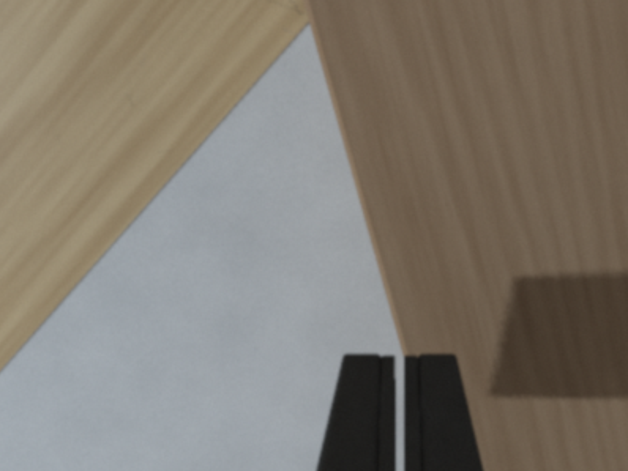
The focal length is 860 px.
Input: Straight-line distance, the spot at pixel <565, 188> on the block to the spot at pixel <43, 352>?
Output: 0.131 m.
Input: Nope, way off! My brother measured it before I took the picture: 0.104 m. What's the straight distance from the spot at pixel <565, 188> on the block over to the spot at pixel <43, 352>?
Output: 0.104 m.
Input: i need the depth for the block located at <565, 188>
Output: 0.097 m.
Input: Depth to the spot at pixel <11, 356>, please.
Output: 0.162 m.
